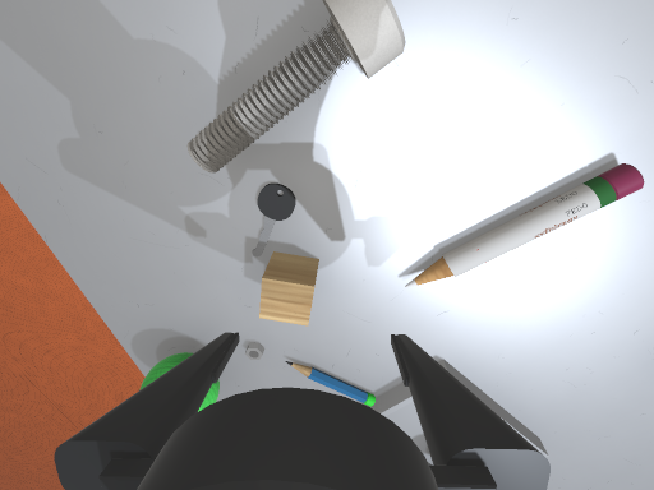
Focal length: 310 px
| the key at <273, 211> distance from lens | 191 mm |
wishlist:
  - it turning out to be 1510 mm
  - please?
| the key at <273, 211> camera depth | 191 mm |
